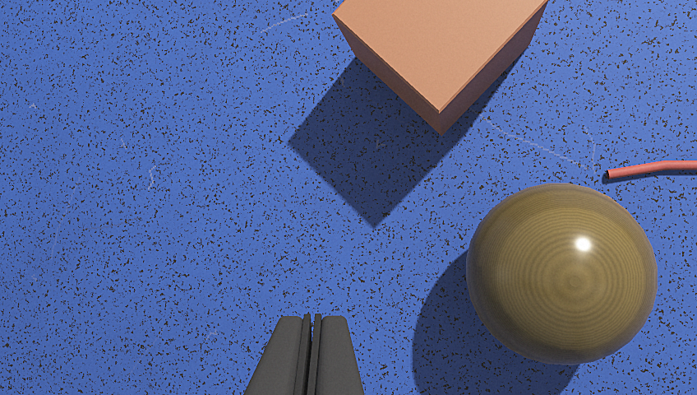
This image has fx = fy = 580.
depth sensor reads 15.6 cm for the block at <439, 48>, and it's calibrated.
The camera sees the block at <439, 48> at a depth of 15.6 cm.
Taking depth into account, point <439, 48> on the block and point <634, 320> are 8.6 cm apart.
